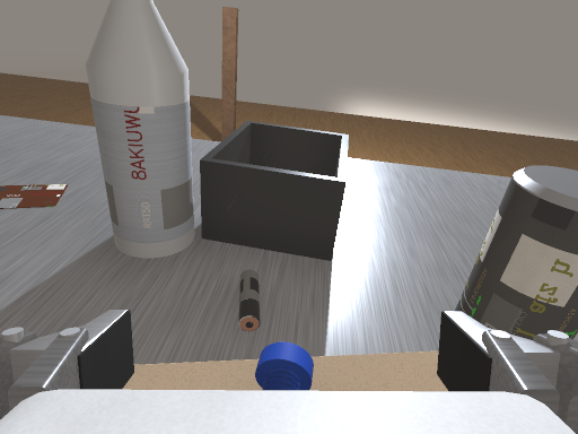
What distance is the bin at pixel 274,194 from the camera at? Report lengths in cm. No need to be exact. 30 centimeters
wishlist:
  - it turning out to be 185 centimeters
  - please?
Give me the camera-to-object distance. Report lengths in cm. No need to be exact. 30 centimeters
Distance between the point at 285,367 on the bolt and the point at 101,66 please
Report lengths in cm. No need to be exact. 22 centimeters
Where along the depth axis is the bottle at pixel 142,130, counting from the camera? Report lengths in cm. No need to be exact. 25 centimeters
